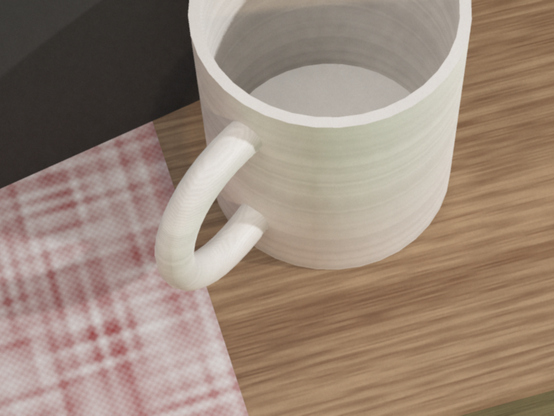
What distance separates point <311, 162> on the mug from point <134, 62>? Around 3 inches, point to point.
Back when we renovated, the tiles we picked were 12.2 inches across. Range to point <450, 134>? It's roughly 15.6 inches from the lens.
